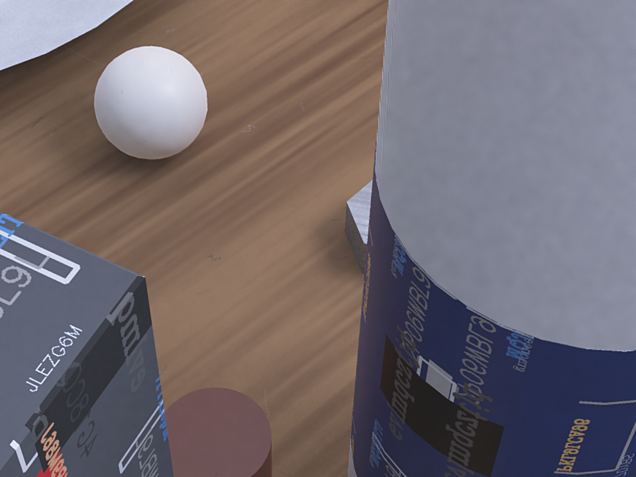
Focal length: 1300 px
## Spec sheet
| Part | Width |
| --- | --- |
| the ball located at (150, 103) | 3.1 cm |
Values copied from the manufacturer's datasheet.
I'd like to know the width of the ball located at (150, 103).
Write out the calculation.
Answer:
Actual size = 3.1 cm (given)
So the width is 3.1 cm.
